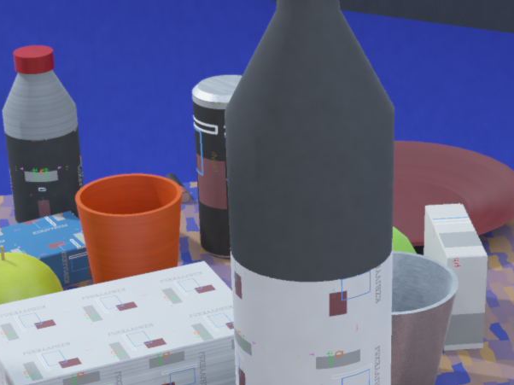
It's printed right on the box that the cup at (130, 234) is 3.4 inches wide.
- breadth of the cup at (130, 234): 3.4 inches
